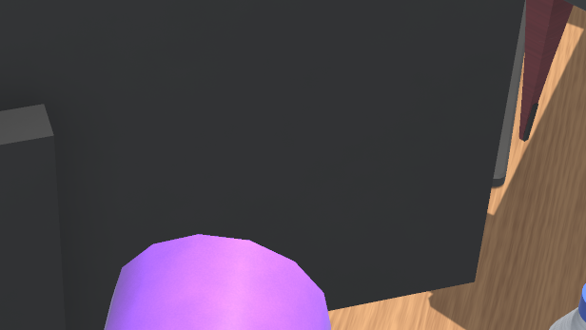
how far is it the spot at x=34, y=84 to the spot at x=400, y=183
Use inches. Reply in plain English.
Going straight from the spot at x=34, y=84 to the spot at x=400, y=183 covers 9.4 inches.
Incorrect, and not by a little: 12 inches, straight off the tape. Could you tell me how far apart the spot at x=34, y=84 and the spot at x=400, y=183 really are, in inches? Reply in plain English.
The spot at x=34, y=84 and the spot at x=400, y=183 are 12 inches apart.
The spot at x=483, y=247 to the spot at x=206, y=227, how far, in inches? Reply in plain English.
Measured in 3D, the distance from the spot at x=483, y=247 to the spot at x=206, y=227 is 14.9 inches.
